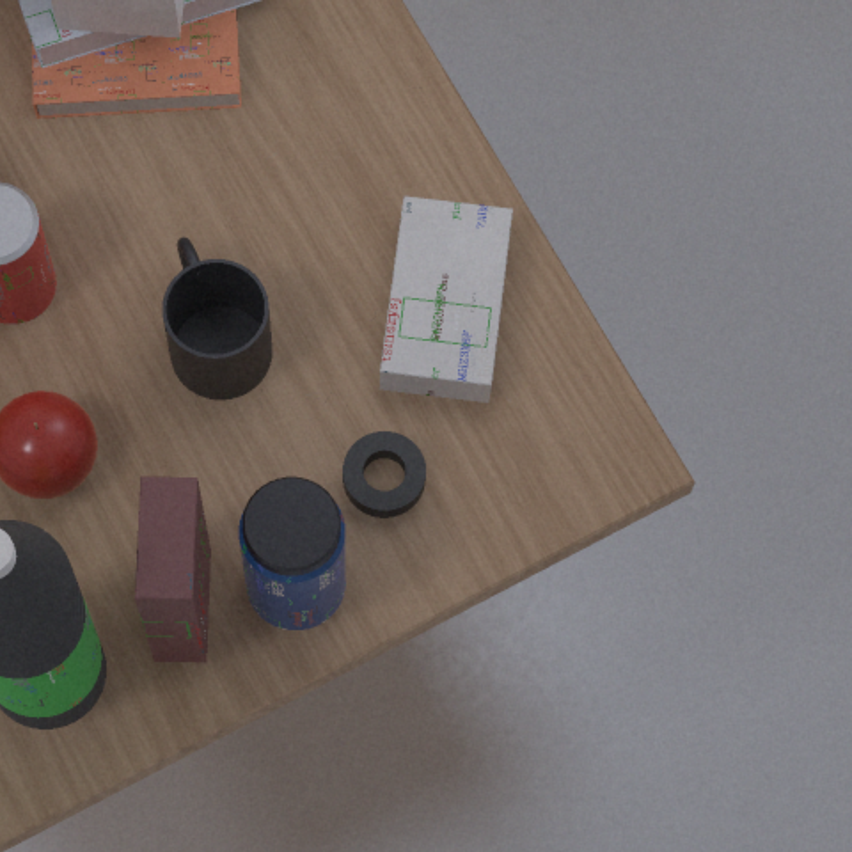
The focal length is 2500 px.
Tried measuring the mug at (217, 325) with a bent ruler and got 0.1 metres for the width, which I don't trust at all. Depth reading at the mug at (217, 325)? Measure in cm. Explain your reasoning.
Physical span ≈ 8.0 cm
Edges: (164, 322), (269, 313)
Span in pixels = √((269 − 164)² + (322 − 313)²) = 105 px
Distance from the camera = focal length × physical span ÷ span in pixels = 2500 × 8.0 ÷ 105 = 190.5 cm
